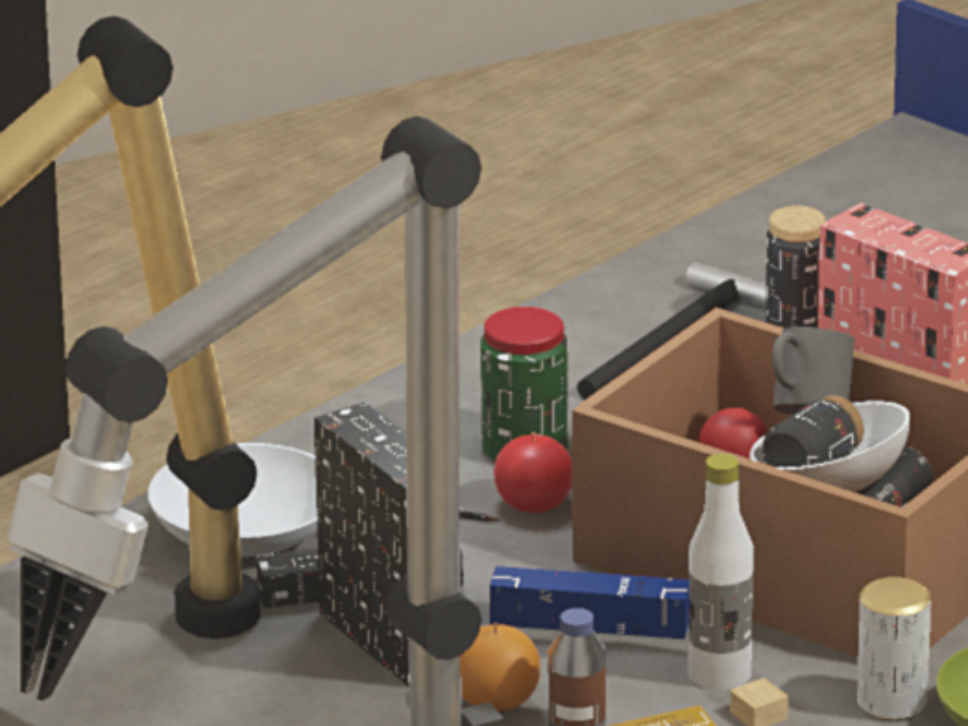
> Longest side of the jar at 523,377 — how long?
0.13m
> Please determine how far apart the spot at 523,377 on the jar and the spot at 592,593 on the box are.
0.34m
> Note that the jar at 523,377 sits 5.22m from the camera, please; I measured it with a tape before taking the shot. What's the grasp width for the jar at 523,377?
0.09m
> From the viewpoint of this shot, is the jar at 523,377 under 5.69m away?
yes
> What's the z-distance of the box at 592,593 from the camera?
4.97m
